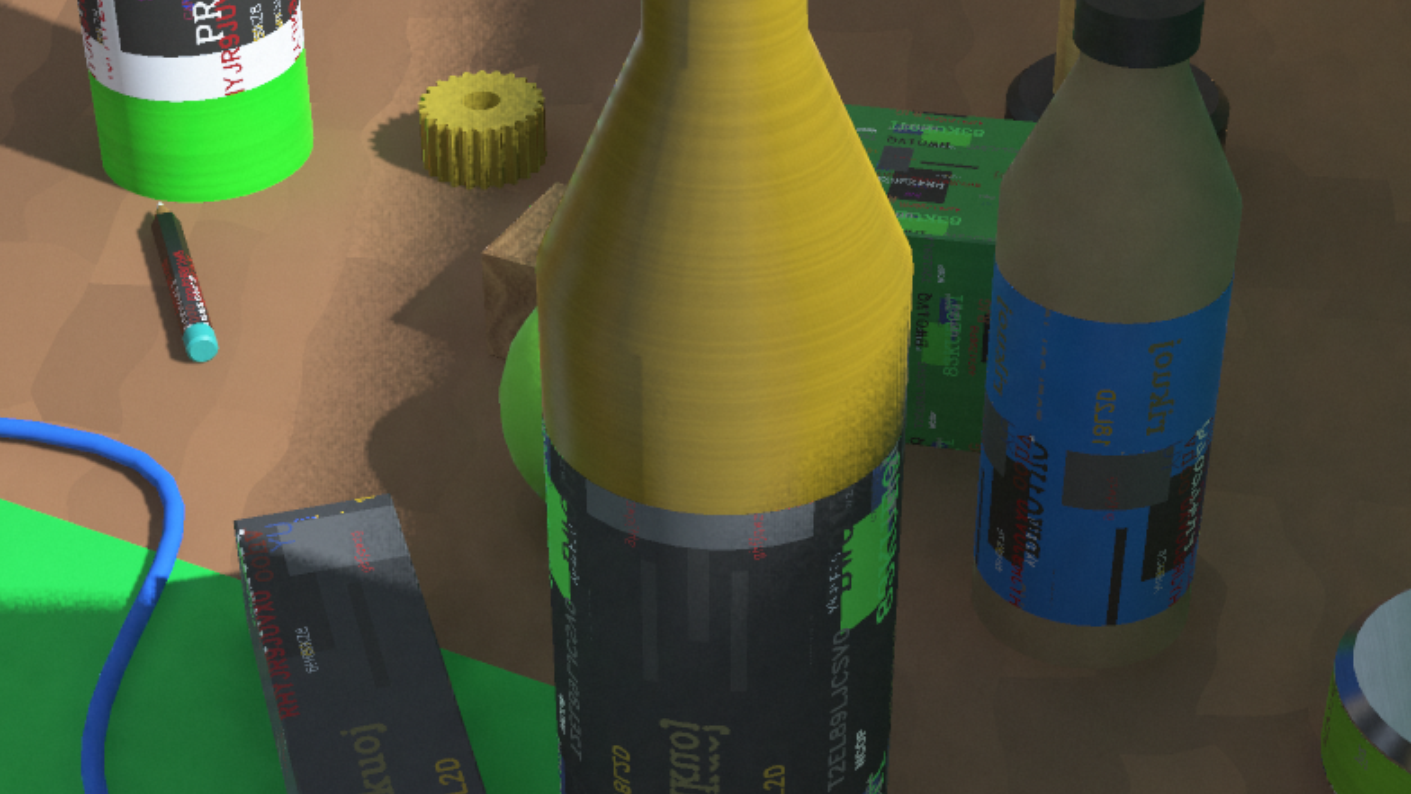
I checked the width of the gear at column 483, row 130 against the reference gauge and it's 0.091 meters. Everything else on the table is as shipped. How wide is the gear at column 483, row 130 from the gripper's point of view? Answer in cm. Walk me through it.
Physical size = 9.1 cm (given)
So the width is 9.1 cm.
